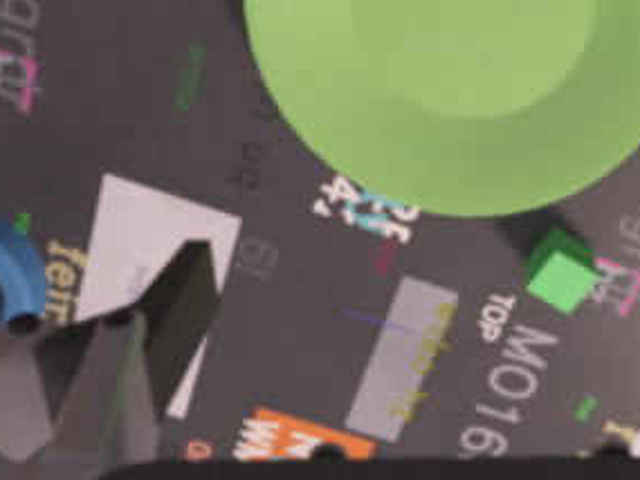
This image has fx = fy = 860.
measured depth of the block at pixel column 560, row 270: 0.403 m
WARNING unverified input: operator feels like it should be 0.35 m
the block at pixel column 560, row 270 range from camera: 0.403 m
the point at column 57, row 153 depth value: 0.453 m
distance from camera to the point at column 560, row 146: 0.385 m
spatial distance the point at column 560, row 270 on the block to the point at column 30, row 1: 0.275 m
